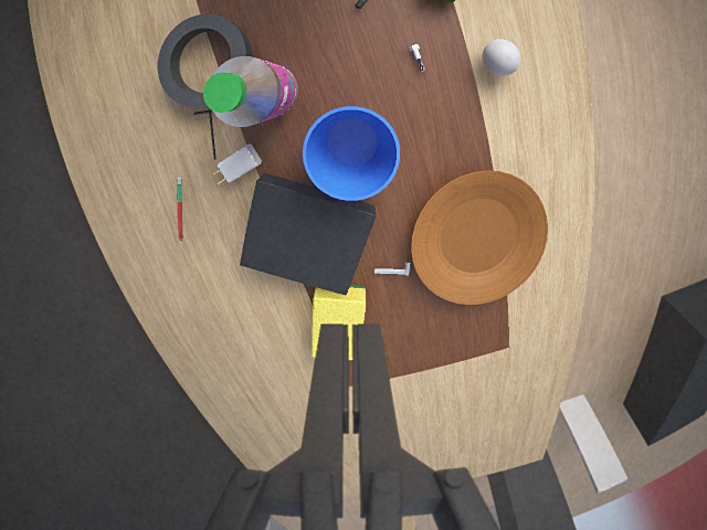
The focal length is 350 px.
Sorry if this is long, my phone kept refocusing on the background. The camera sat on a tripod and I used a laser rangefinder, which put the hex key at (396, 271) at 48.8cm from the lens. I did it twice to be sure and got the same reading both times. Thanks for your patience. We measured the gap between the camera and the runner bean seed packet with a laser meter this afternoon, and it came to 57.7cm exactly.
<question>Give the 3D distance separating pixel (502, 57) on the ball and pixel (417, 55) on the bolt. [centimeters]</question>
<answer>9.9</answer>
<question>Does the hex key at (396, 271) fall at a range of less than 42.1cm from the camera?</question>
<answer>No.</answer>
